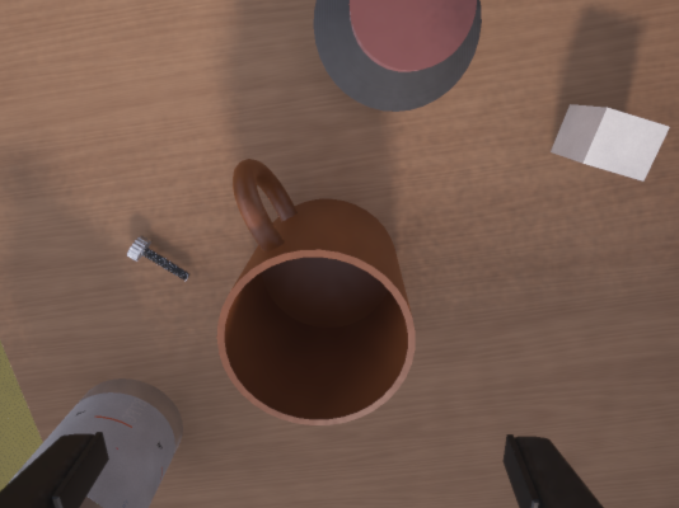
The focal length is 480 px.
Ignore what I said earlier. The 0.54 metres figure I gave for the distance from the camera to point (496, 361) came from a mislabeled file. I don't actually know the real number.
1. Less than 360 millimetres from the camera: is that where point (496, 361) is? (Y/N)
Y
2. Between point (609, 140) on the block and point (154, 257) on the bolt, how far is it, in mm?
243 millimetres
